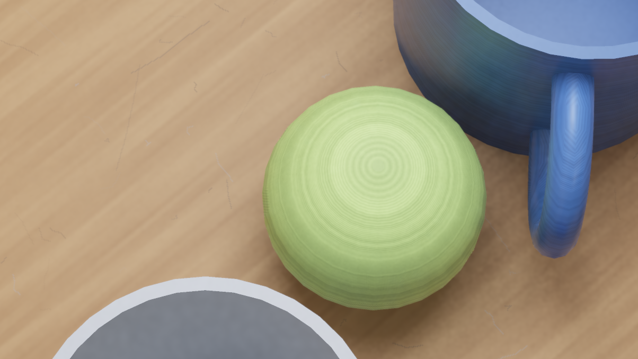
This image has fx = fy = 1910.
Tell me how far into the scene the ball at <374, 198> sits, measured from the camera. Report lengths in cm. That's 43.9 centimetres.
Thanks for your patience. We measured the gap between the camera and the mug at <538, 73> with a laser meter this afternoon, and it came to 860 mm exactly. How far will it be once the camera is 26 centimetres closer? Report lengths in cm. That comes to 60 centimetres.
